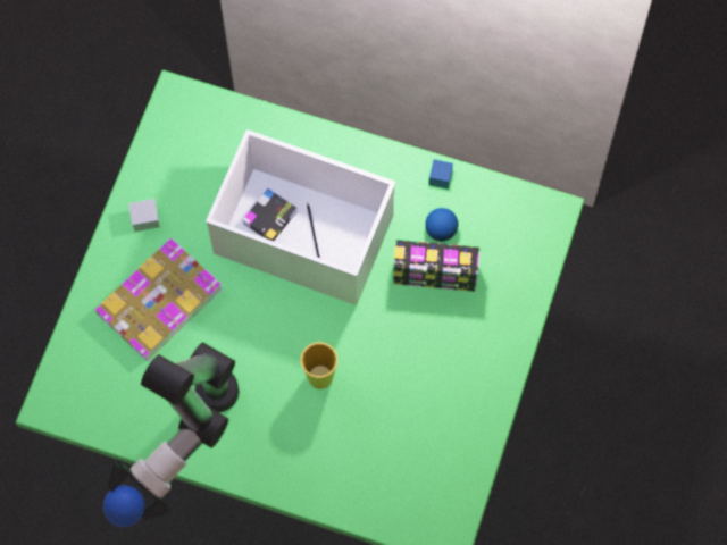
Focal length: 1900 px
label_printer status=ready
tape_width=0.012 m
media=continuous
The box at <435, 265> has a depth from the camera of 3.59 m.
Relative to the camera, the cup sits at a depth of 3.61 m.
